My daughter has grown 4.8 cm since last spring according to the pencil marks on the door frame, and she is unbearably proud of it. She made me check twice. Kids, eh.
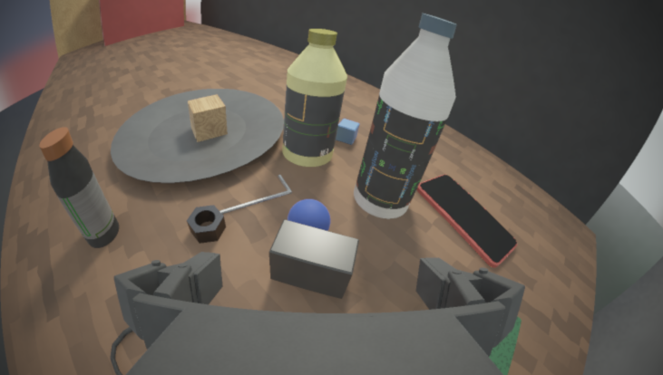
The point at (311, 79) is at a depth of 26.9 cm.
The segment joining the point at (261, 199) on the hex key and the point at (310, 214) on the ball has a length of 7.7 cm.
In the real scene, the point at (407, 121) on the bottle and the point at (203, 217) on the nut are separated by 20.9 cm, point to point.
